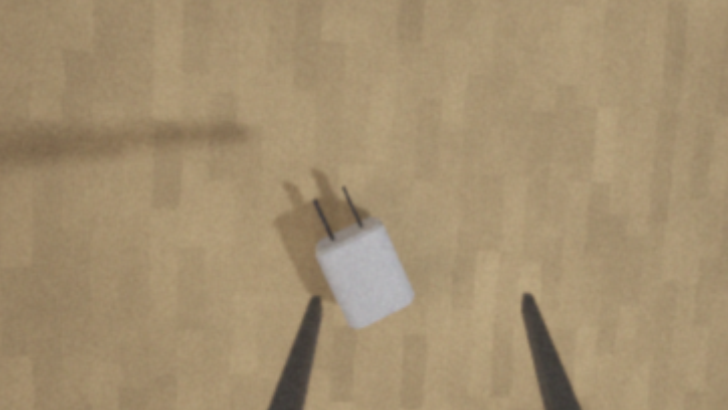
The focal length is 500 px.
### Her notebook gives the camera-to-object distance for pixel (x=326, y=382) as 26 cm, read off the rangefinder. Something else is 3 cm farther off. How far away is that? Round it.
29 cm

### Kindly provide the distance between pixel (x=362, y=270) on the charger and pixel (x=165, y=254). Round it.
Approx. 9 cm

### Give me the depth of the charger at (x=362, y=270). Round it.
Approx. 22 cm

